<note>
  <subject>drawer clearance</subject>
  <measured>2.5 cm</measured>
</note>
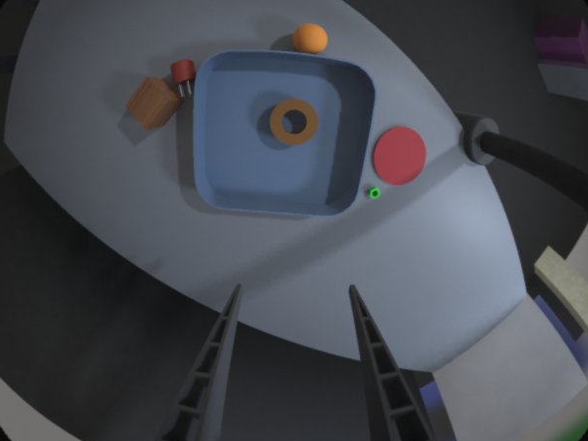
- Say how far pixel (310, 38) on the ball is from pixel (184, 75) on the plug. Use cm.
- roughly 15.8 cm
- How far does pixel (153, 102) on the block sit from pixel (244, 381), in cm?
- roughly 61.4 cm
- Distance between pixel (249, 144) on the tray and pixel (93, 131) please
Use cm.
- roughly 29.4 cm
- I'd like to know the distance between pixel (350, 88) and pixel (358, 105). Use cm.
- roughly 2.7 cm
